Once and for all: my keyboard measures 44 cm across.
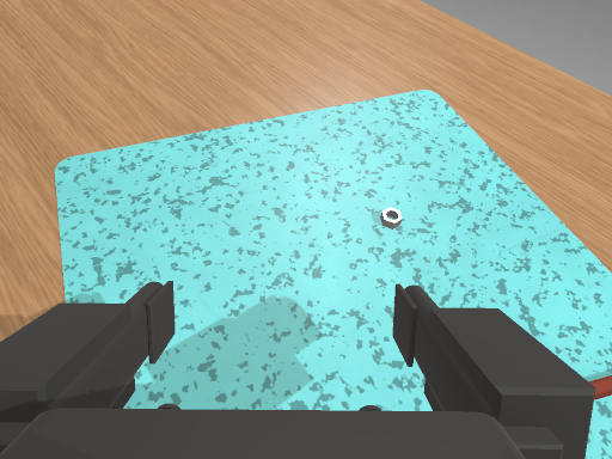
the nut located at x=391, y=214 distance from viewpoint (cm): 23
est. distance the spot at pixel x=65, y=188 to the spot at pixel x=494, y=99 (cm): 27.8
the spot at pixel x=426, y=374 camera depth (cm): 12
